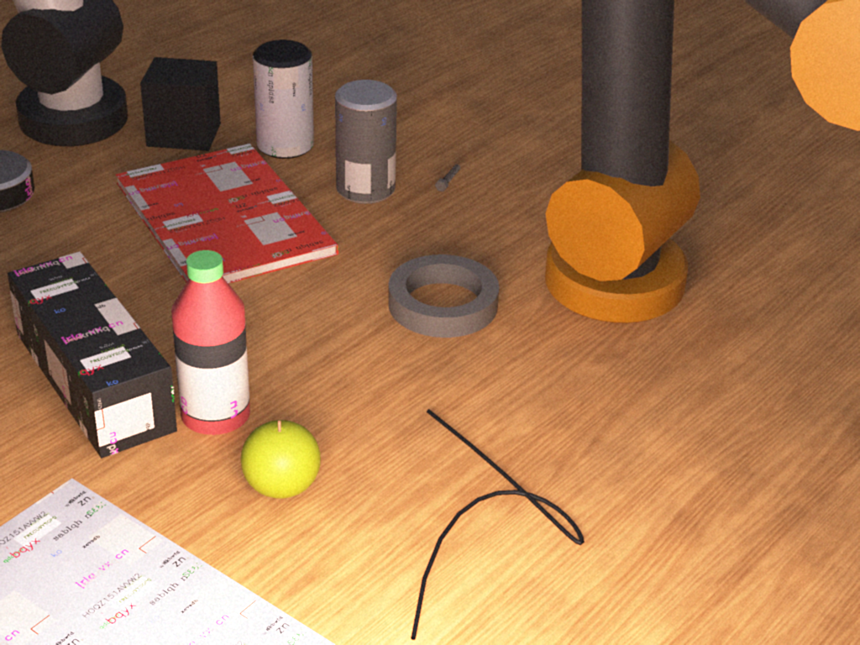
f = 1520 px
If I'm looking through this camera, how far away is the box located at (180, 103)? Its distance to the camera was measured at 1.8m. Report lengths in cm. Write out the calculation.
Depth = 180.0 cm, as given
There's nothing to calculate: the depth is 180.0 cm.
